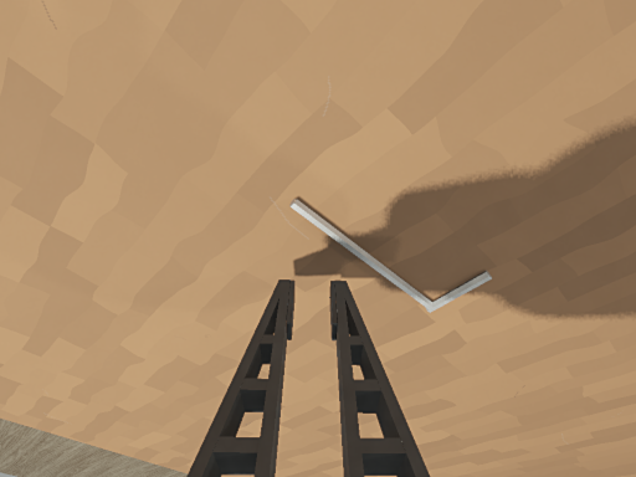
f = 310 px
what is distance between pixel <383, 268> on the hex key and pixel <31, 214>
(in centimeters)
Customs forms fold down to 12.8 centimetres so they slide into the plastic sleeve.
13.7 centimetres

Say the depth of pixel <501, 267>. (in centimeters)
12.6 centimetres

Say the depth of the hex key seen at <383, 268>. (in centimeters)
12.5 centimetres

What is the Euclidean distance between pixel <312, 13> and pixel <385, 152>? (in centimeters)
4.2 centimetres

